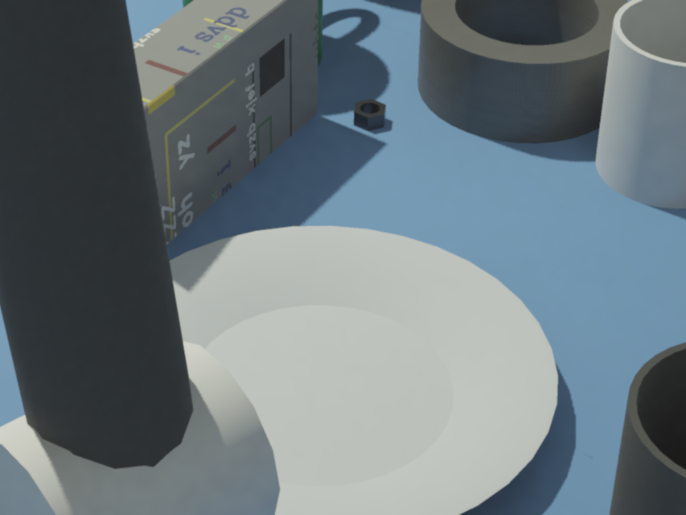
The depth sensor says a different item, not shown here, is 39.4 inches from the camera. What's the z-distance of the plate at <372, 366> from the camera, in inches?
28.7 inches

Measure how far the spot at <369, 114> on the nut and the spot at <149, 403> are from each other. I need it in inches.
15.6 inches

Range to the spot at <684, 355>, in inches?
23.3 inches

